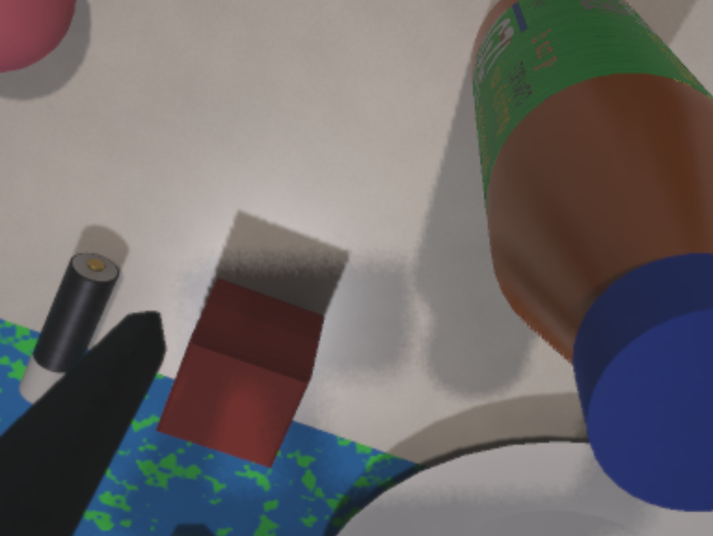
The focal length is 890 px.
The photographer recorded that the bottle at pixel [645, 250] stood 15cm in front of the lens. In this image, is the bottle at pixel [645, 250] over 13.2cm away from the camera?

yes

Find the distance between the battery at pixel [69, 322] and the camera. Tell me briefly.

35.8cm from the camera.

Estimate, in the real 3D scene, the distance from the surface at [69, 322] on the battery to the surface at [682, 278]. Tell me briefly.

27.5cm

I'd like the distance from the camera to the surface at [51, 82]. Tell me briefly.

33.1cm.

